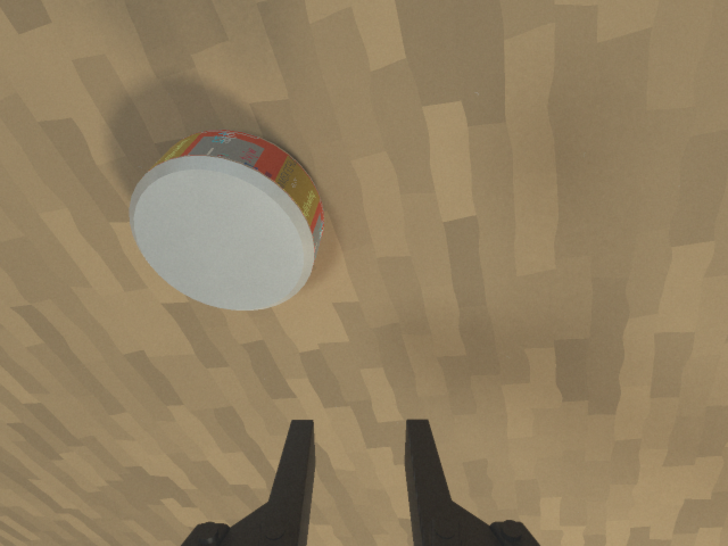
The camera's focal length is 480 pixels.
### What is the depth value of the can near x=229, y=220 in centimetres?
20.7 cm

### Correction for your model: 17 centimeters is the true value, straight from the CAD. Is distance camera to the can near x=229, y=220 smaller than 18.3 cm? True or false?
true

